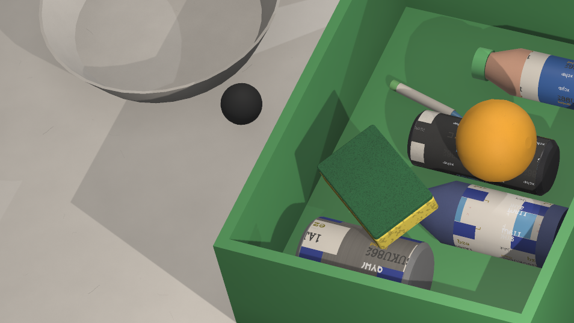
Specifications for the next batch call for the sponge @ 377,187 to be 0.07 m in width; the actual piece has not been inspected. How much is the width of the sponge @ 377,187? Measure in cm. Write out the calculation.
Distance ≈ 300.3 cm
Endpoints: (349, 209), (406, 163)
Size in the image = √((406 - 349)² + (209 - 163)²) = 73 px
Focal length ≈ 3370 px
Actual size = distance · size in the image / focal length = 300.3 · 73 / 3370 = 6.5 cm
